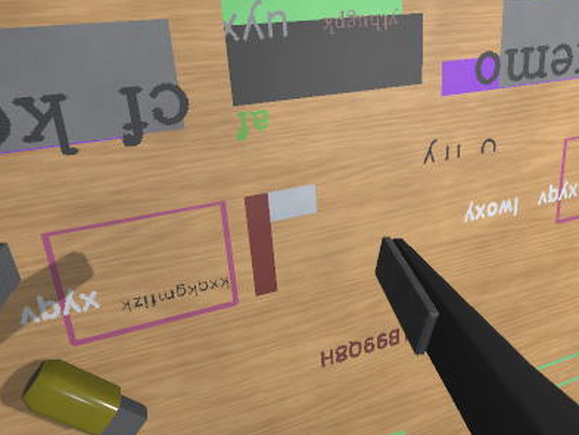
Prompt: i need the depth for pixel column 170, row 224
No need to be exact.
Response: ~17 centimetres

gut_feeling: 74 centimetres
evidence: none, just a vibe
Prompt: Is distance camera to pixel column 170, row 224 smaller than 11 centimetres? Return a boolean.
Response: false

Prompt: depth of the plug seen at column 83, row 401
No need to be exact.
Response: ~16 centimetres

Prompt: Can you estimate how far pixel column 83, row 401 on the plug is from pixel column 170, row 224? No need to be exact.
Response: ~9 centimetres

